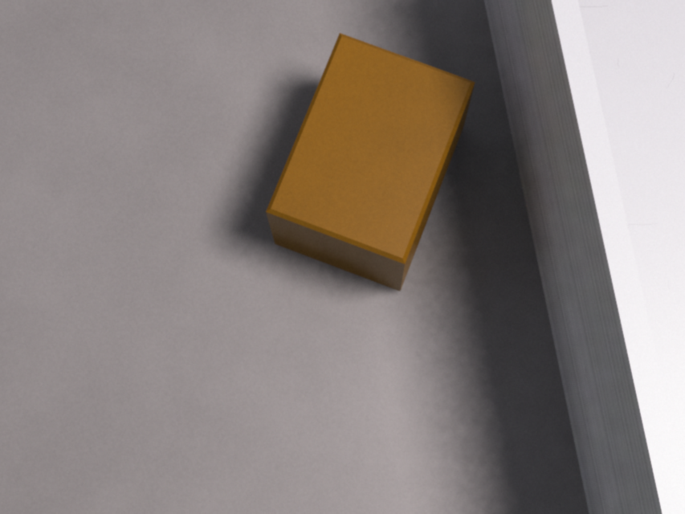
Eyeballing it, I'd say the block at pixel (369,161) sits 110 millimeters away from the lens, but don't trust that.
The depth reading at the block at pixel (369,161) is 291 millimeters.
